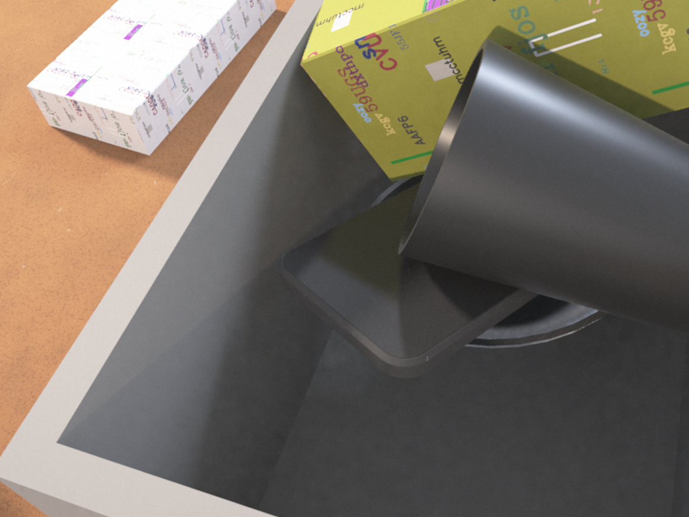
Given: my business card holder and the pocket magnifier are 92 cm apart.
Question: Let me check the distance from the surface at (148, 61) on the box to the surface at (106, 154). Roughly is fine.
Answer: 7 cm

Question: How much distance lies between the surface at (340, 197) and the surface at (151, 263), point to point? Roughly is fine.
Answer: 16 cm

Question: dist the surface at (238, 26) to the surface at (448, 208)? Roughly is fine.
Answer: 40 cm

